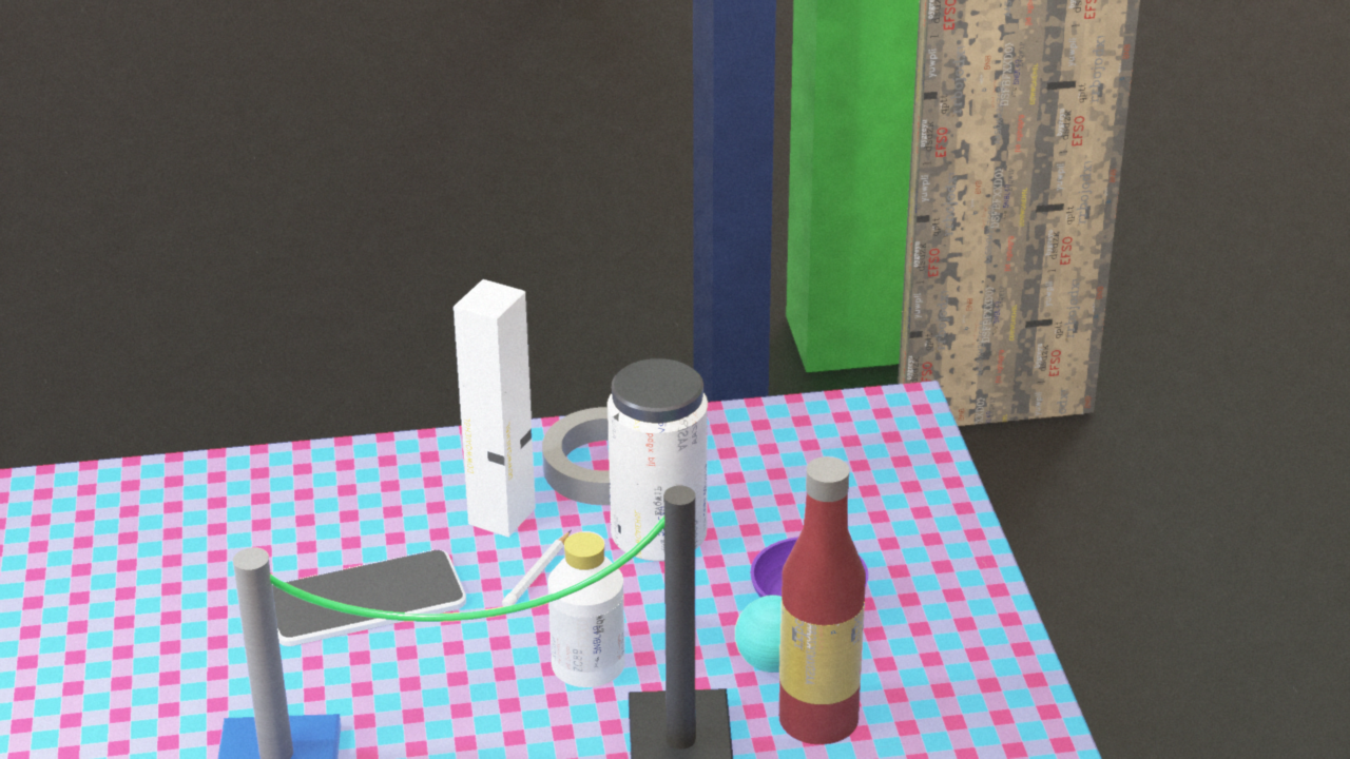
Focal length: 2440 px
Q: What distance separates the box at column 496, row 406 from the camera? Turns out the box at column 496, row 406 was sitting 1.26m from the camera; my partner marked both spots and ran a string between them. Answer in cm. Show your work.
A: Depth ≈ 126.0 cm (as stated)
Answer: 126.0 cm
